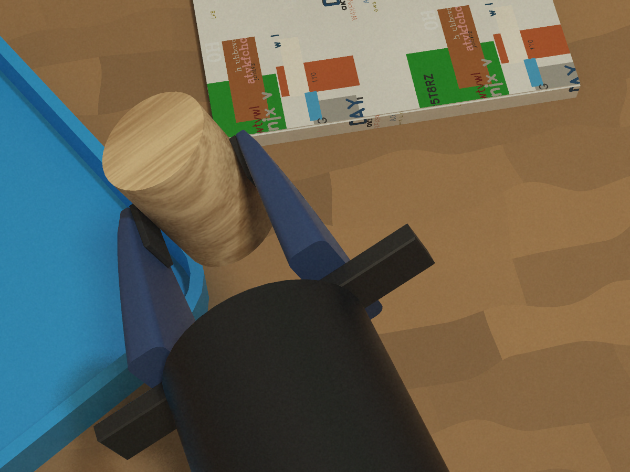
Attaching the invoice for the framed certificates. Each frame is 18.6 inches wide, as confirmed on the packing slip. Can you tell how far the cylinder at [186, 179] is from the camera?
13.3 inches.
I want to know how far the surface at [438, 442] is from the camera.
Its depth is about 23.2 inches.
